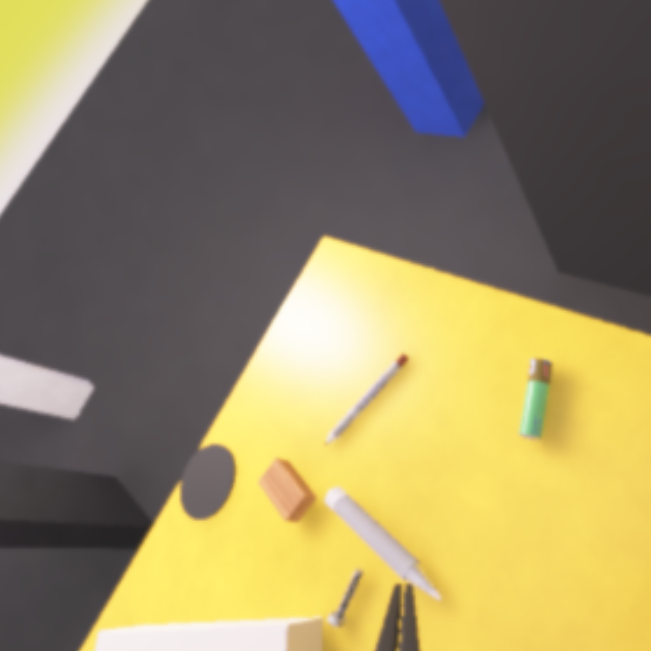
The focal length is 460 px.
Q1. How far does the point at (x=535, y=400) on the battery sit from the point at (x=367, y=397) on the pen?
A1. 172 millimetres

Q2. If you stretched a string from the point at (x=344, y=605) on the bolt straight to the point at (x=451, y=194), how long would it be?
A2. 1330 millimetres

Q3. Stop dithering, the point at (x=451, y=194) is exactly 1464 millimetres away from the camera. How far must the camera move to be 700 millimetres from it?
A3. 764 millimetres

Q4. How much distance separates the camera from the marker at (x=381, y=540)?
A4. 375 millimetres

